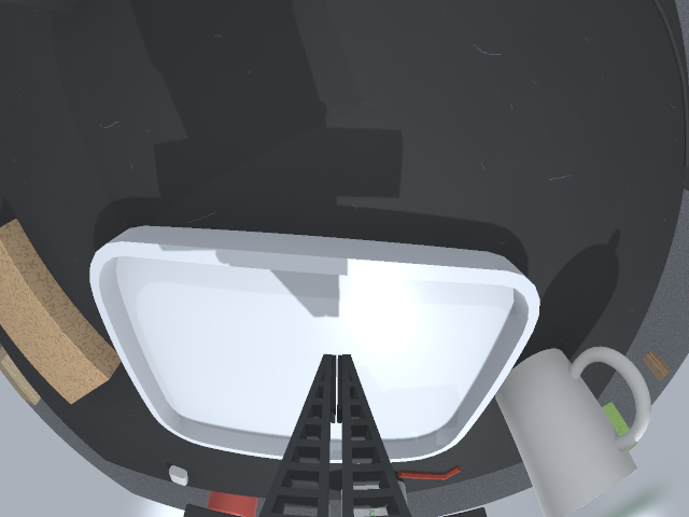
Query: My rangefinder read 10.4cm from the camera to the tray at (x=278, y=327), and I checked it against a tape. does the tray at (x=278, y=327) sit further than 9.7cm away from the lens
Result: Yes
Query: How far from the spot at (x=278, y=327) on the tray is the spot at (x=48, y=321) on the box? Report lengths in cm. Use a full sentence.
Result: The segment joining the spot at (x=48, y=321) on the box and the spot at (x=278, y=327) on the tray has a length of 12.6cm.
